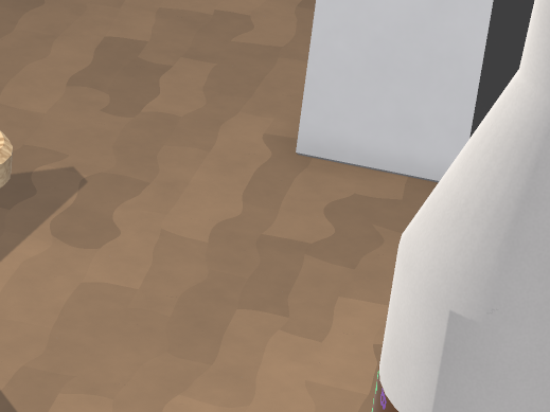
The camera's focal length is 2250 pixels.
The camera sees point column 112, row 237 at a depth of 2.415m.
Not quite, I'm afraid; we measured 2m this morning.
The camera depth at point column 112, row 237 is 2m.
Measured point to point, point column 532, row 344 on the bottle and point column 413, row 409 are 0.034m apart.
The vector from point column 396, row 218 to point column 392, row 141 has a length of 0.102m.
